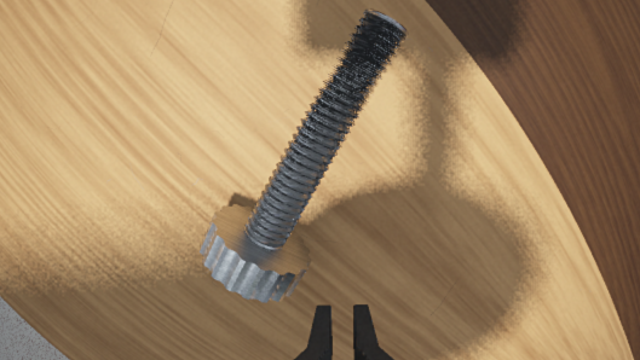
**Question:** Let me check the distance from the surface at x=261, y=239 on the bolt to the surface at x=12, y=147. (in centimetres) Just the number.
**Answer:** 13.8

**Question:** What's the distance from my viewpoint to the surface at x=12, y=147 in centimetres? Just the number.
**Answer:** 13.2

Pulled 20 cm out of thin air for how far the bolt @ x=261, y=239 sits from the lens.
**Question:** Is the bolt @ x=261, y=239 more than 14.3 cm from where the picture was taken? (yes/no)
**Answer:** no

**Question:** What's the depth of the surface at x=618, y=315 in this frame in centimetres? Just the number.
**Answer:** 17.3

